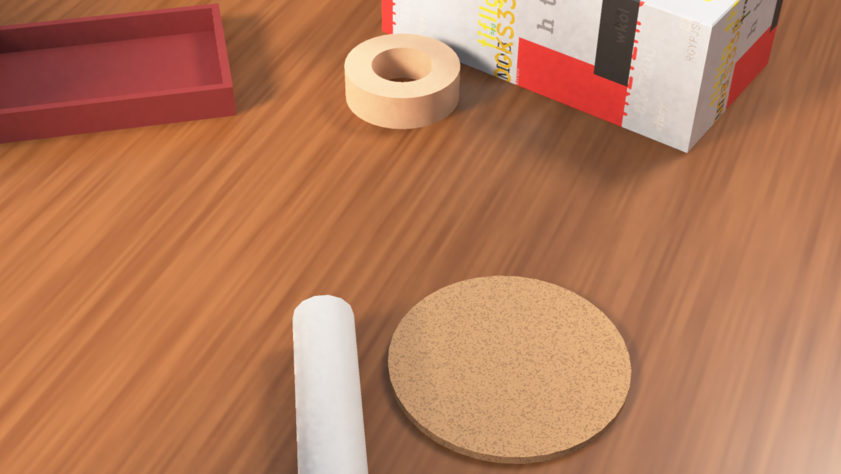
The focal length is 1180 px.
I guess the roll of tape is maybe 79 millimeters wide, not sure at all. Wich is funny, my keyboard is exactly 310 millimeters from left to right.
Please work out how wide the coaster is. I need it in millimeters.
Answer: 97 millimeters
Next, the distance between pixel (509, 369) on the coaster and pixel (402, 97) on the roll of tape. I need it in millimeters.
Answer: 173 millimeters
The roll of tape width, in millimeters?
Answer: 57 millimeters
